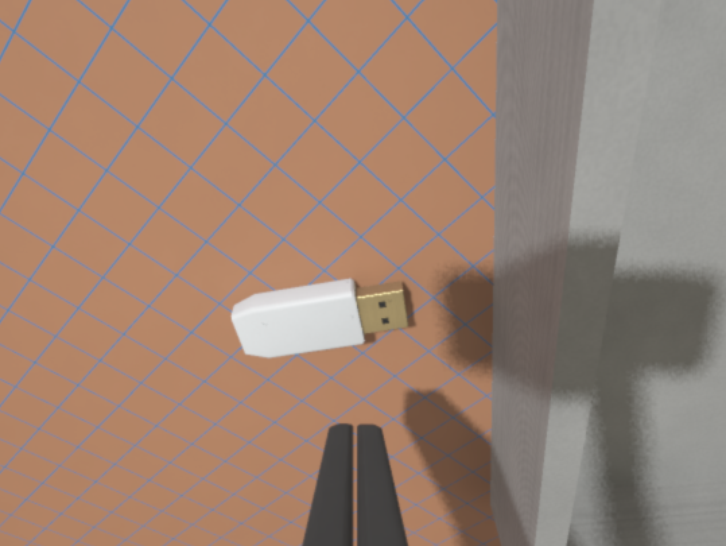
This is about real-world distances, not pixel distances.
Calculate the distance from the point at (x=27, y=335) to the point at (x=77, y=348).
Close to 1.3 cm.

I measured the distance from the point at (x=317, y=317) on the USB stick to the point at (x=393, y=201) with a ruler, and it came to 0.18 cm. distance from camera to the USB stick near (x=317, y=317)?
Roughly 12.9 cm.

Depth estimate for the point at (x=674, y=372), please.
The depth is 15 cm.

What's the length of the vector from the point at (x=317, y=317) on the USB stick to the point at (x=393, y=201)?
0.18 cm can't be right. It looks like about 3.4 cm.

